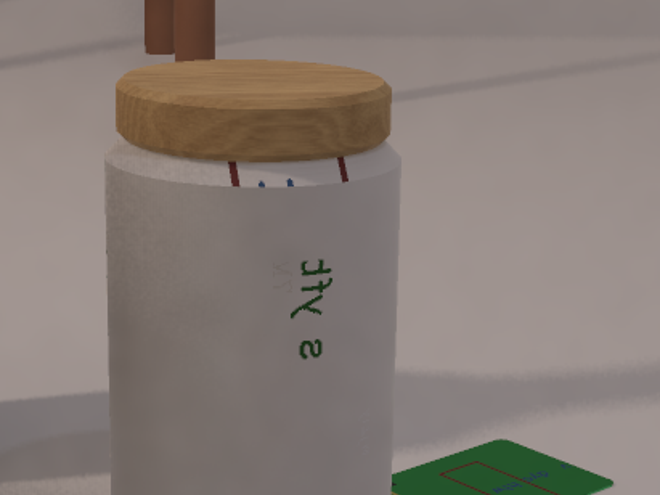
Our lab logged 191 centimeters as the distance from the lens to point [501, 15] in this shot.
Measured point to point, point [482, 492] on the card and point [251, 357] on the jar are 17 centimeters apart.
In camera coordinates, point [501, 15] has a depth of 191 centimeters.
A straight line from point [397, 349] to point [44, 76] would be 77 centimeters long.
